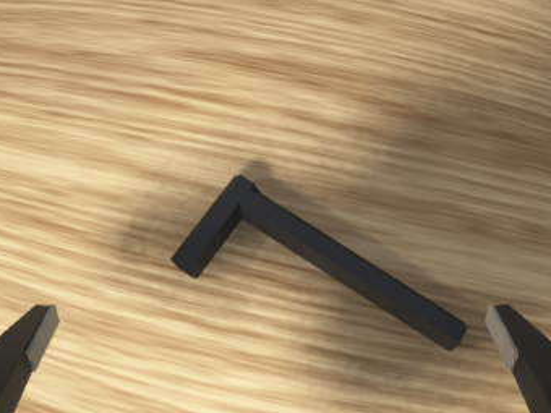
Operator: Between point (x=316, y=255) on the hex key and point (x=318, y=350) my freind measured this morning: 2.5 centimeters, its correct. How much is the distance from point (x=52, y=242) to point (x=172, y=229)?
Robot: 3.6 centimeters.
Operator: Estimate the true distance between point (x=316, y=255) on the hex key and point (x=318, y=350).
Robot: 2.5 centimeters.
